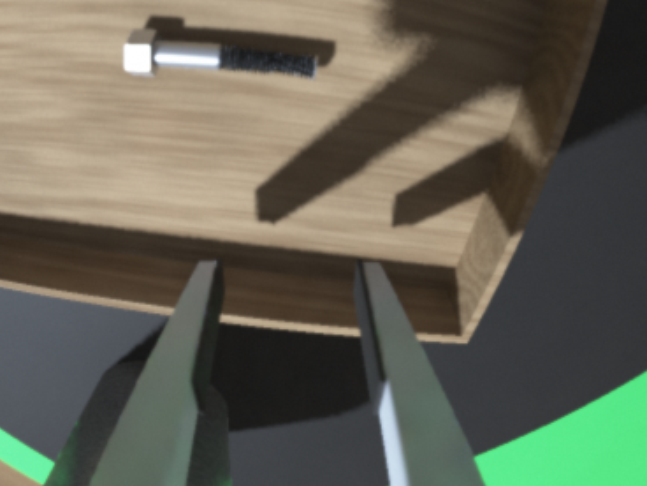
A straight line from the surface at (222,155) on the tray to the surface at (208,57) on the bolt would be 2.8 cm long.
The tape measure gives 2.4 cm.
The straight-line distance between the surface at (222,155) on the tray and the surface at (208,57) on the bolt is 2.4 cm.
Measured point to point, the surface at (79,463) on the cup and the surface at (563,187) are 14.6 cm apart.
